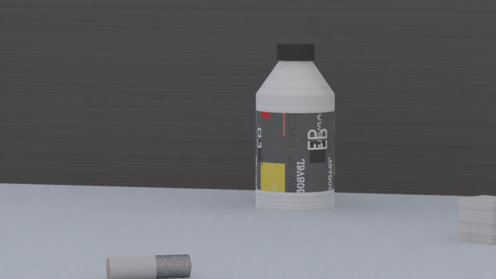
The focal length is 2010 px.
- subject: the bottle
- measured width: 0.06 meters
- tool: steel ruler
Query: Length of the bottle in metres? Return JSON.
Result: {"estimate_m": 0.13}
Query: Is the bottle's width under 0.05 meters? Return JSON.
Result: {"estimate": false}
